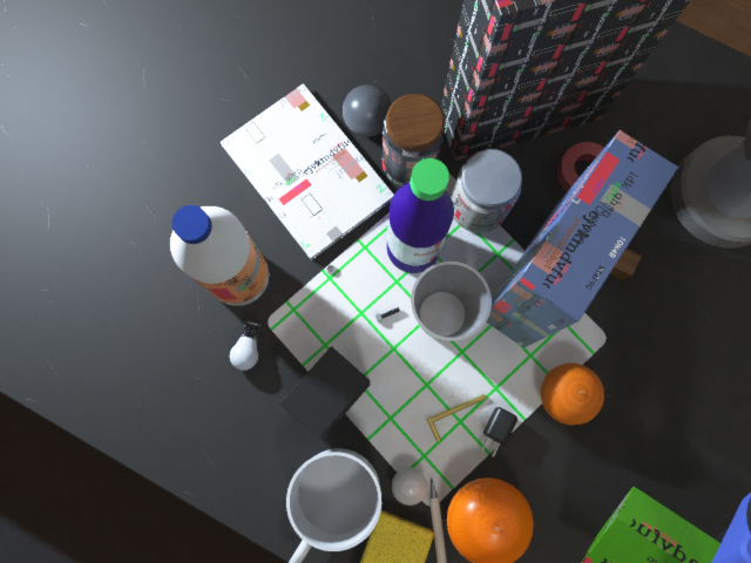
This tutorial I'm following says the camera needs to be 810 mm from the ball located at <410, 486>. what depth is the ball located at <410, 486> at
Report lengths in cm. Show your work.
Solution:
Real size ≈ 3.4 cm
Endpoints: (392, 486), (426, 486)
Size in the image = 426 - 392 = 34 px
Focal length ≈ 700 px
Distance = focal length · real size / size in the image = 700 · 3.4 / 34 = 70.0 cm
